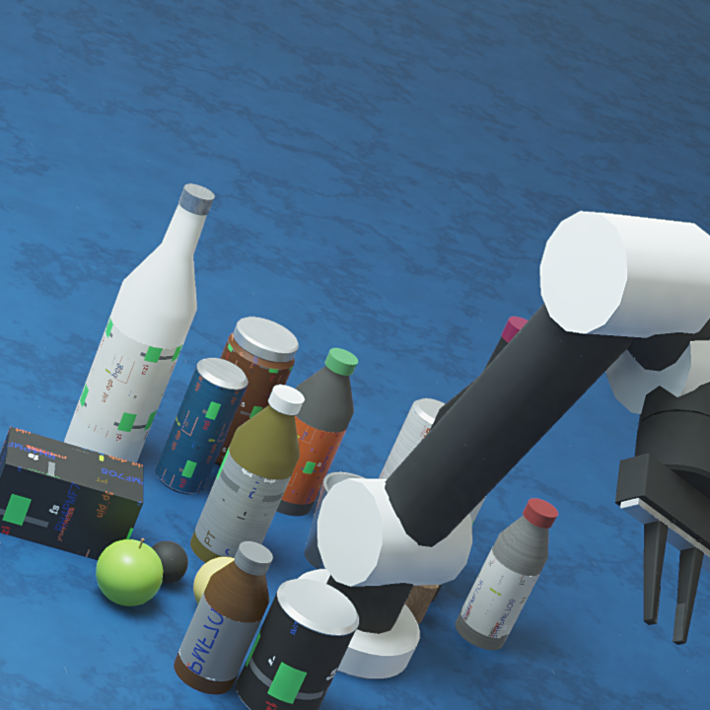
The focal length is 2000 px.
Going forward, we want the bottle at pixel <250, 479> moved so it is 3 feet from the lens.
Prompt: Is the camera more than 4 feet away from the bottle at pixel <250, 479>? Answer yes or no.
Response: yes

